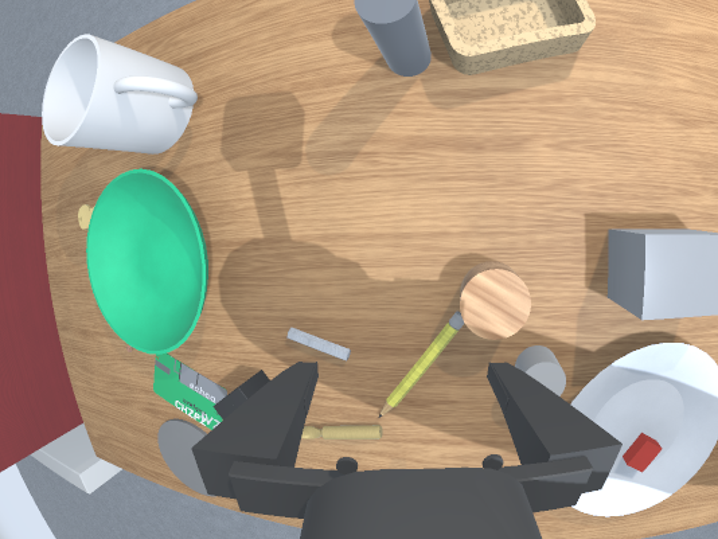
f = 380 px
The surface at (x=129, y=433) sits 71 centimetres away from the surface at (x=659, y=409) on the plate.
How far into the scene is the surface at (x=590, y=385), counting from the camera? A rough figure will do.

27 centimetres.

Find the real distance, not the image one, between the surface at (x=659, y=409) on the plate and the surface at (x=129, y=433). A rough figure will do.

It's 71 centimetres, as stated.

